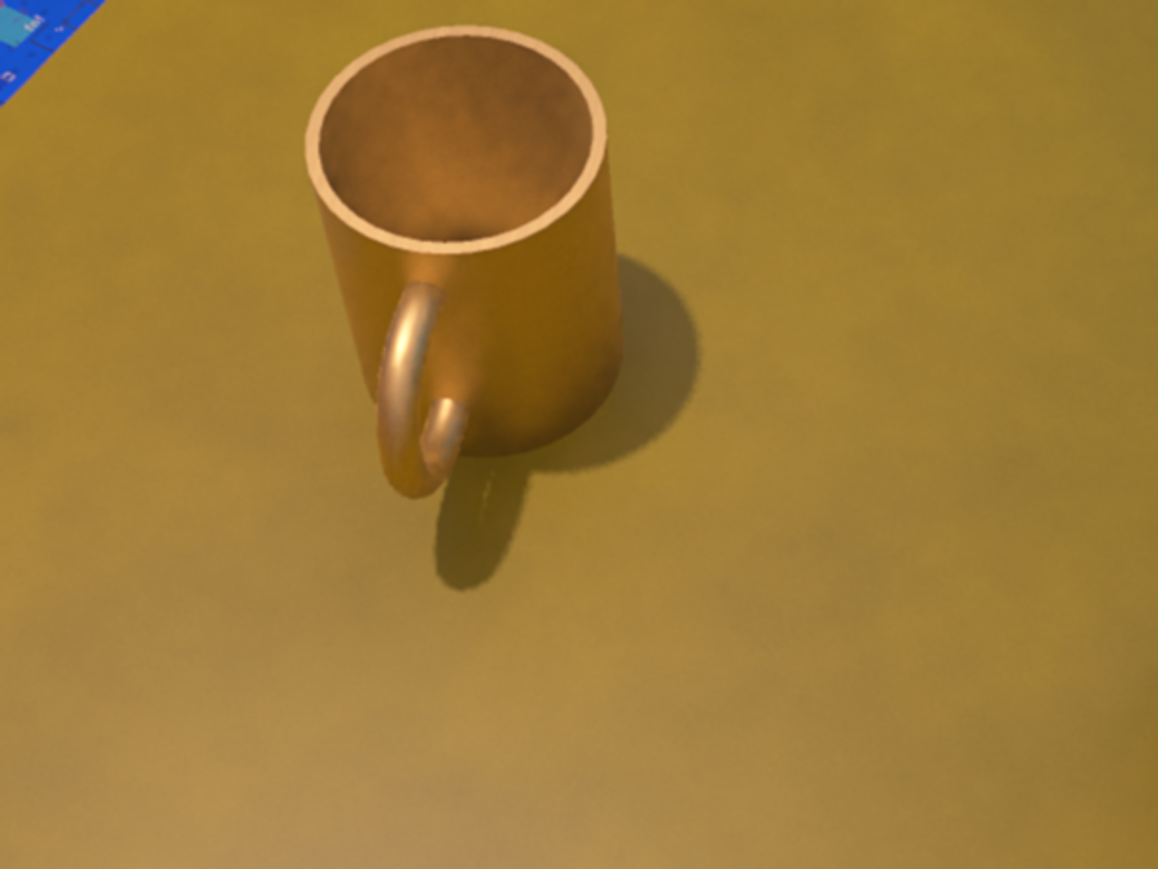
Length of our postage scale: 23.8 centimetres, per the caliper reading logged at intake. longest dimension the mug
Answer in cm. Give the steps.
Depth ≈ 53.4 cm
Endpoints: (428, 29), (532, 450)
Size in the image = √((532 - 428)² + (450 - 29)²) = 434 px
Focal length ≈ 2150 px
Real size = depth · size in the image / focal length = 53.4 · 434 / 2150 = 10.8 cm
